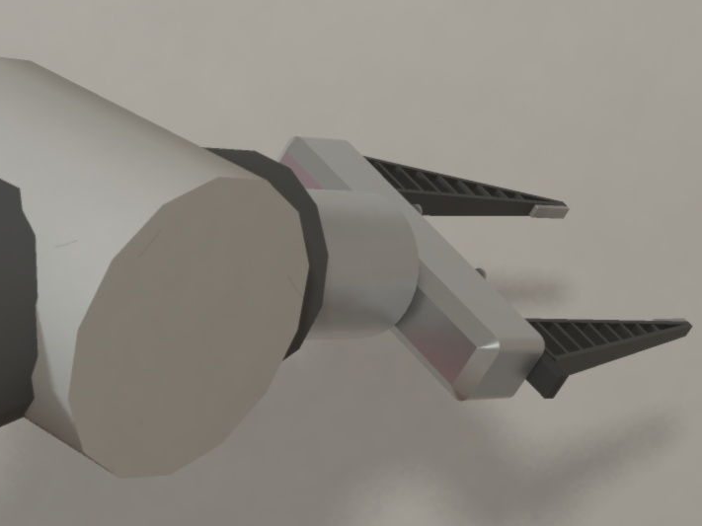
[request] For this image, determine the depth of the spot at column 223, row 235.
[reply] 26 inches
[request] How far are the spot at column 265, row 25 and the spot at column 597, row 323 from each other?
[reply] 10 inches
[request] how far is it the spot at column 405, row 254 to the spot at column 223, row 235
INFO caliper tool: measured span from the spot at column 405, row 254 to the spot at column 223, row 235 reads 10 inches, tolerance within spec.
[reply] 10 inches
